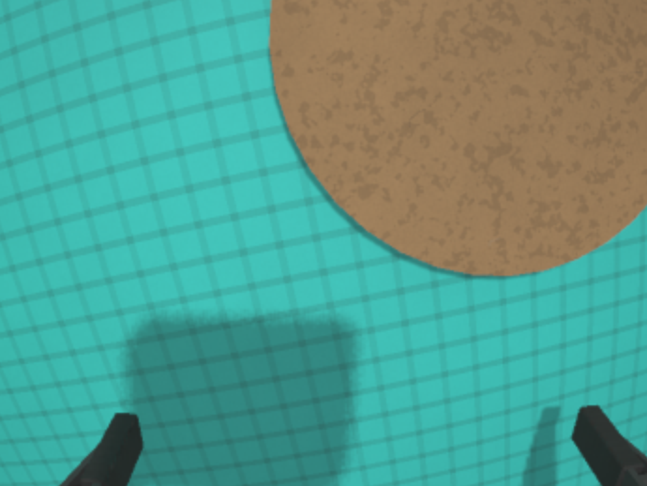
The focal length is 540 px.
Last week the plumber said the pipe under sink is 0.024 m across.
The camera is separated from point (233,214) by 0.117 m.
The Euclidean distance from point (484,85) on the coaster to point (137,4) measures 0.076 m.
